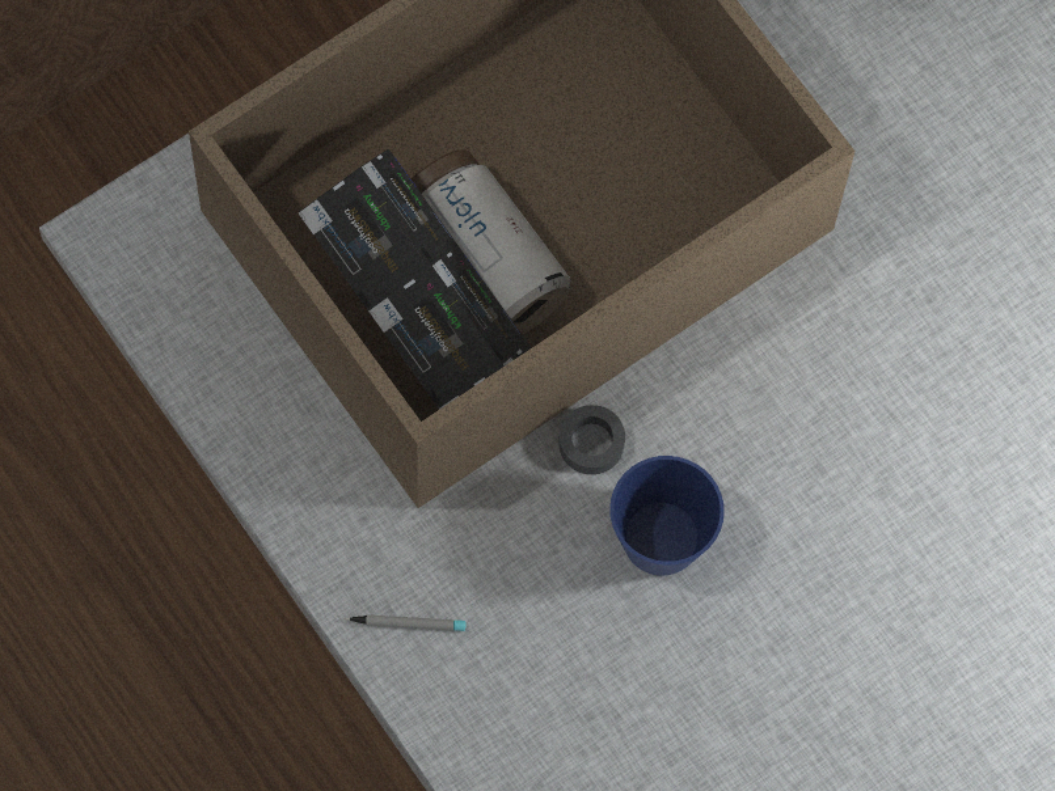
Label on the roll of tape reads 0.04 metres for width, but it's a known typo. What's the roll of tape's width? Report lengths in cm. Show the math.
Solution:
Depth ≈ 313.3 cm
Edges: (560, 435), (624, 443)
Size in pixels = √((624 − 560)² + (443 − 435)²) = 64 px
Focal length ≈ 4060 px
True size = depth × size in pixels ÷ focal length = 313.3 × 64 ÷ 4060 = 4.9 cm
